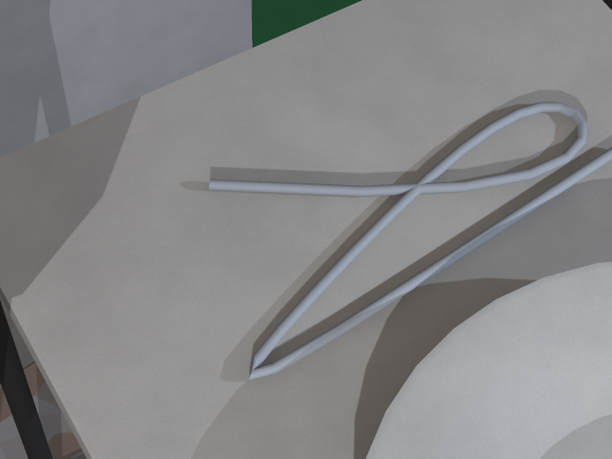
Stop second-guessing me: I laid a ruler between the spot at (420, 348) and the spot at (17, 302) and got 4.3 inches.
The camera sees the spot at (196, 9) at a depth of 34.2 inches.
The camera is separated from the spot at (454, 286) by 15 inches.
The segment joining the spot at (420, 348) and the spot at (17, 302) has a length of 4.3 inches.
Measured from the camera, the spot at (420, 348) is 14.6 inches away.
